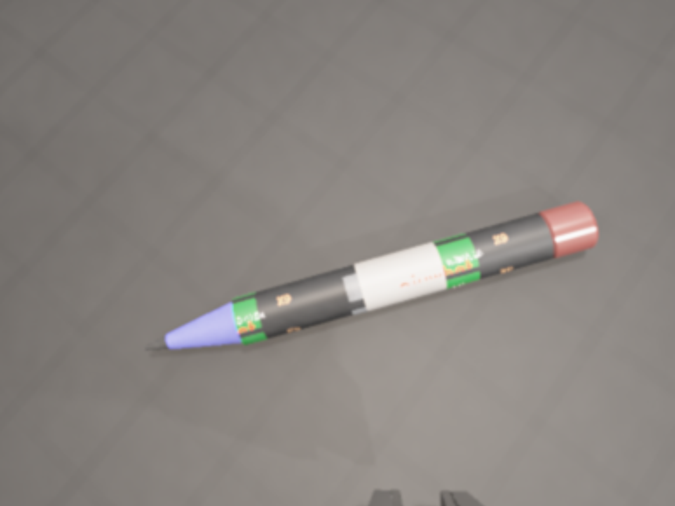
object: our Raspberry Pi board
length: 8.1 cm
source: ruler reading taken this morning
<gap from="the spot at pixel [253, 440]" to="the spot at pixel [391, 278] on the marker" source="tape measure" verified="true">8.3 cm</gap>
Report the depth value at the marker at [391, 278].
23.5 cm
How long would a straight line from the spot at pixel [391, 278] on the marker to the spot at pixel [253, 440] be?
8.3 cm
